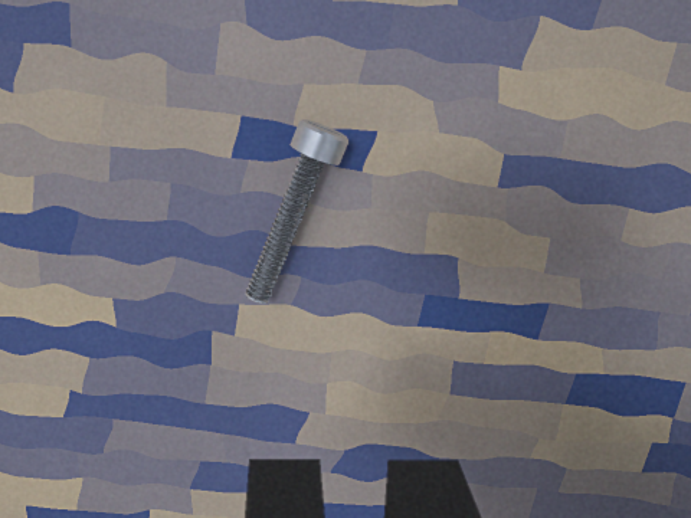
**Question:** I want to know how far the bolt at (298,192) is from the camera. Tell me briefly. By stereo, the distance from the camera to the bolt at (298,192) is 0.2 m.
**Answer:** From what you told me, 0.2 m.

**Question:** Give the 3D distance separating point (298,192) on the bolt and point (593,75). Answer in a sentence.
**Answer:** I get 0.091 m.

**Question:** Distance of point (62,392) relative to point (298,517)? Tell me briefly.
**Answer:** Straight line: 0.171 m.

